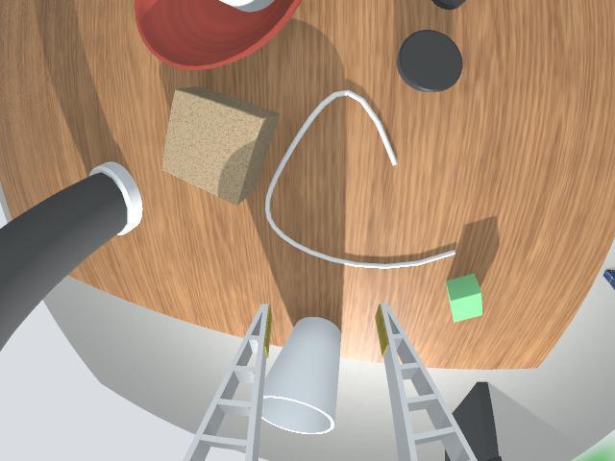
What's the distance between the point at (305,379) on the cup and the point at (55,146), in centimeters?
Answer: It's about 45.5 cm.
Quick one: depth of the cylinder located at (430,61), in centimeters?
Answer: About 14.2 cm.
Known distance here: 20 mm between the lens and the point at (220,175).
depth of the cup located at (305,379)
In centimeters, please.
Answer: About 21.8 cm from the camera.
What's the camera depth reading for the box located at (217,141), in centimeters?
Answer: Roughly 19.1 cm.
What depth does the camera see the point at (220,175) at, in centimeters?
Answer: 20 mm can't be right. It looks like about 20.4 cm.
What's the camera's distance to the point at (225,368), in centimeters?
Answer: I'd estimate 197.5 cm.
